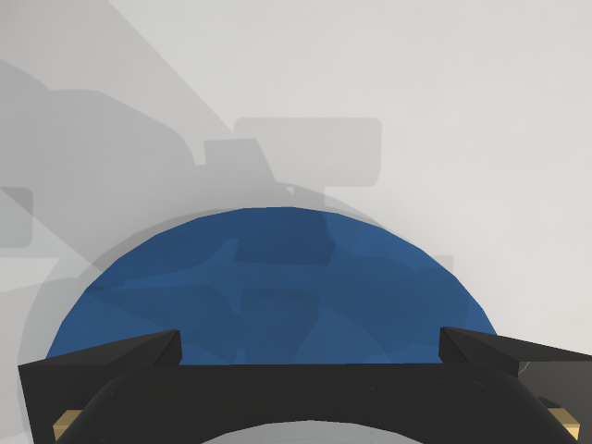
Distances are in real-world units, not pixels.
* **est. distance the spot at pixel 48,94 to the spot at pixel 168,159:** 6.7 cm
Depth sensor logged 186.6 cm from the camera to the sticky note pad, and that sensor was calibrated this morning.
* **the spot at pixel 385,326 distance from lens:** 18.8 cm
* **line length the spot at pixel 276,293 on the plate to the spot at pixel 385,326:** 6.2 cm
